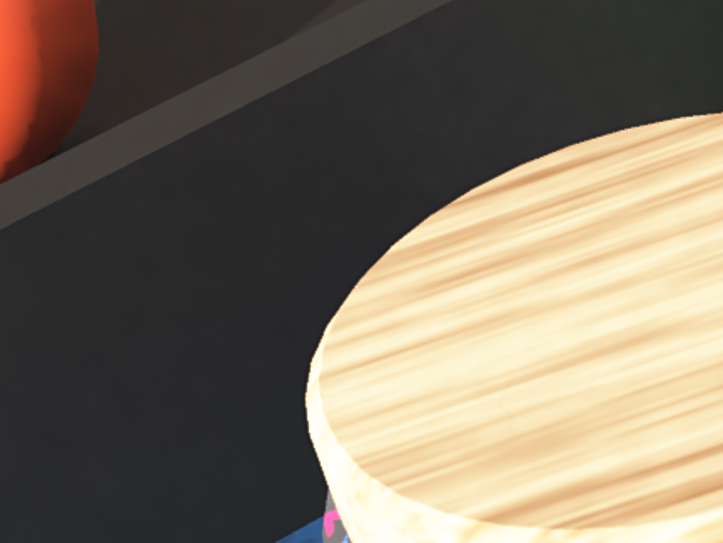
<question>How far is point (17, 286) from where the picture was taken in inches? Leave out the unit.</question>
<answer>15.2</answer>
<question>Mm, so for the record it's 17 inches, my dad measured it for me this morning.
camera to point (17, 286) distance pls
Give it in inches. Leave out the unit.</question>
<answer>17</answer>
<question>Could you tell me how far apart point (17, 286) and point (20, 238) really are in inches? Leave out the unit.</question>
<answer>0.3</answer>
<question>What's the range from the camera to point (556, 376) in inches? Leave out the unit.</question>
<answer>11.8</answer>
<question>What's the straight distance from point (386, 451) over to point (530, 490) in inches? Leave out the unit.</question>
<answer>0.8</answer>
